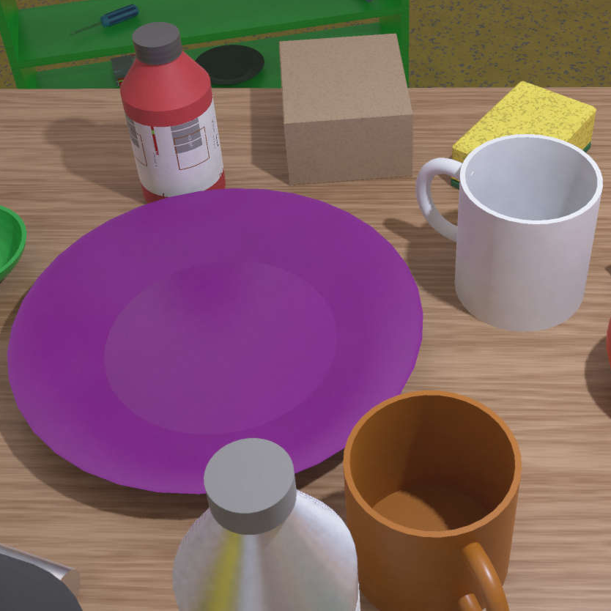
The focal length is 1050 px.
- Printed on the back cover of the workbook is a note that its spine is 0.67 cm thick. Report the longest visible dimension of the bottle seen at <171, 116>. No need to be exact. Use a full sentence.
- Along its longest axis, the bottle seen at <171, 116> measures 12 cm.
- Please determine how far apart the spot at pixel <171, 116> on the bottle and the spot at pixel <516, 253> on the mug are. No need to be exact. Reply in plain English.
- Straight-line distance, the spot at pixel <171, 116> on the bottle to the spot at pixel <516, 253> on the mug: 24 cm.
